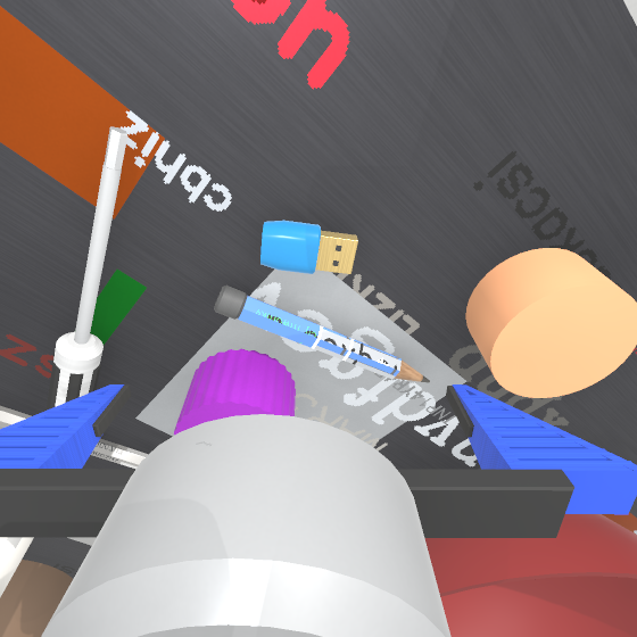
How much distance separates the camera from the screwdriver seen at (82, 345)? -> 0.14 meters
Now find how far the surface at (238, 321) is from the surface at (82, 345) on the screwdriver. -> 0.055 meters
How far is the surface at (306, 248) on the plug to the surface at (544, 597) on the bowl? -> 0.27 meters
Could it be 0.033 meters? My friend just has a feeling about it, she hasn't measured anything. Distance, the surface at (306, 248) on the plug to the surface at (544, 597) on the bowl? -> 0.27 meters
